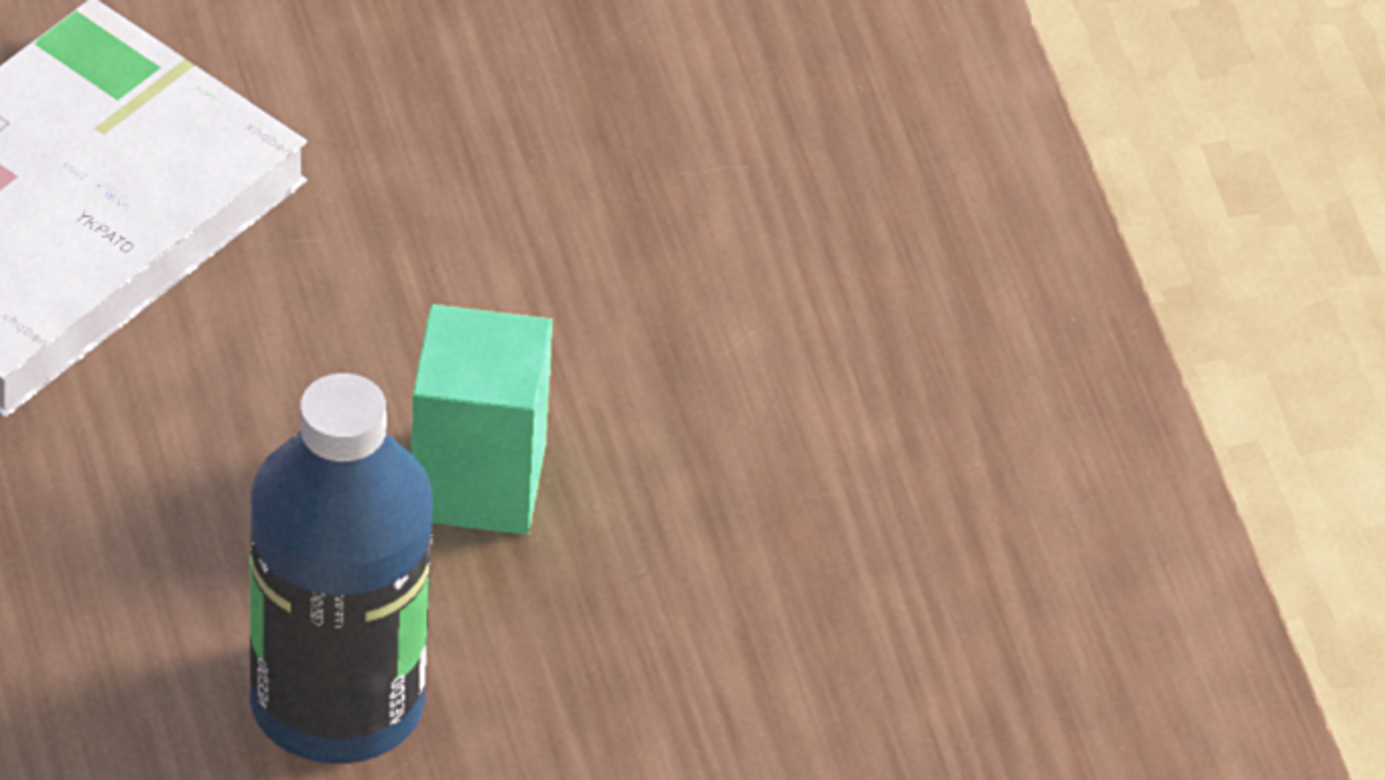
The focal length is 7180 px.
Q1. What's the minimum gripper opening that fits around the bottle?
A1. It measures about 0.06 m.

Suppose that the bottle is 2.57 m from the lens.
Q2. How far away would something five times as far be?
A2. That would be 12.85 m.

